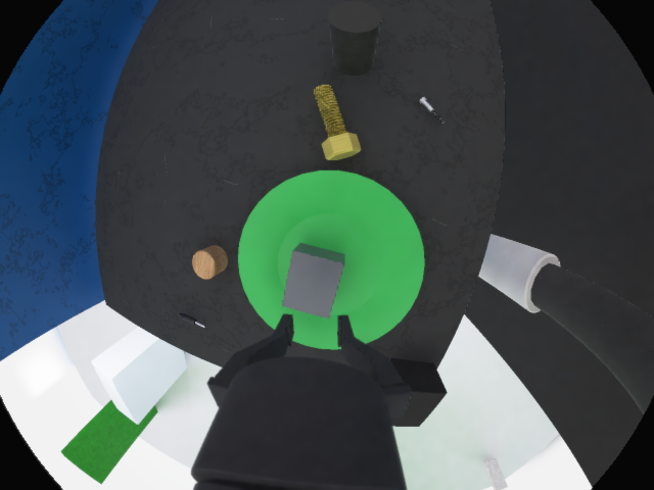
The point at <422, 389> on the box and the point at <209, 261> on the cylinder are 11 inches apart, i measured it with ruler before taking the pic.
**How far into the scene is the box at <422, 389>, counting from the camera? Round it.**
Around 8 inches

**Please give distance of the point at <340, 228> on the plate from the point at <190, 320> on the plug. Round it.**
Around 10 inches

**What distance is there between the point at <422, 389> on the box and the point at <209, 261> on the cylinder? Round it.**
11 inches

